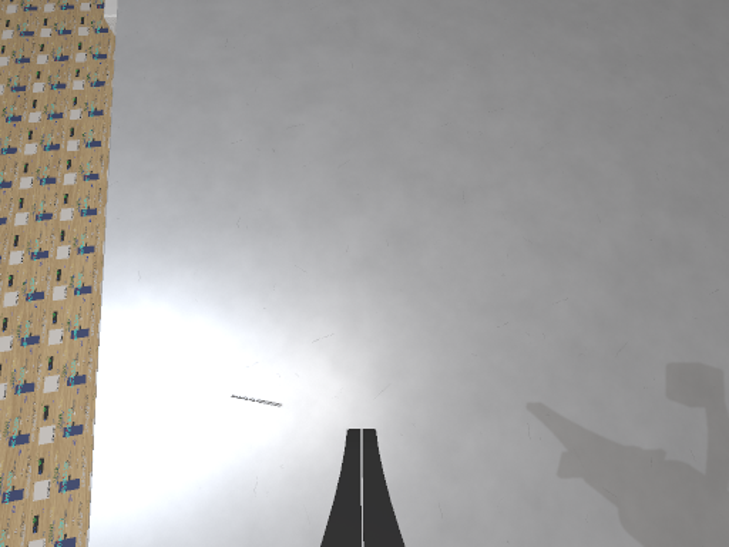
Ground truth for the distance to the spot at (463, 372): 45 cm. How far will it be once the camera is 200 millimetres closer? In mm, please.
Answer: 250
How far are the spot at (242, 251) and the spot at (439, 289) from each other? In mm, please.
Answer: 263
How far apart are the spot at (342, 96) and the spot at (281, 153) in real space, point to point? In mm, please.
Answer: 140
